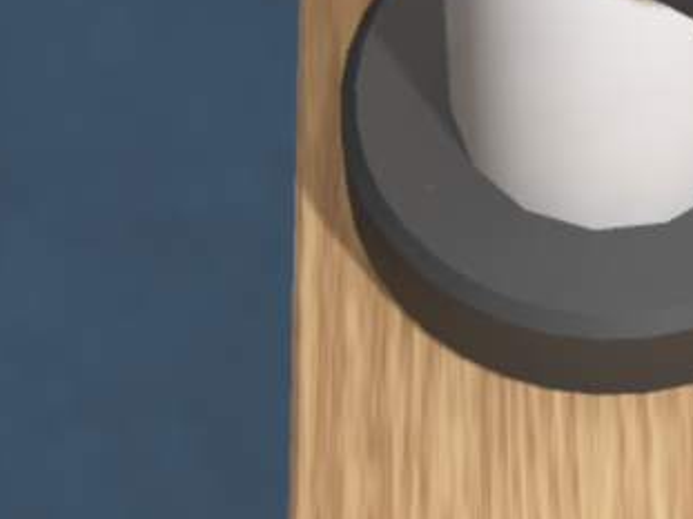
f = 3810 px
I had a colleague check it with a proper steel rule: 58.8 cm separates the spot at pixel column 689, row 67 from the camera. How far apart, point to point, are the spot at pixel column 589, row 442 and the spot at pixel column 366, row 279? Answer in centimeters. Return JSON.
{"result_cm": 4.9}
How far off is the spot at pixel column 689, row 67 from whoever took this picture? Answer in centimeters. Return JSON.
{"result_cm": 58.8}
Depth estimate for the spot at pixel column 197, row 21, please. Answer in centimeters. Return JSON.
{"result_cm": 147}
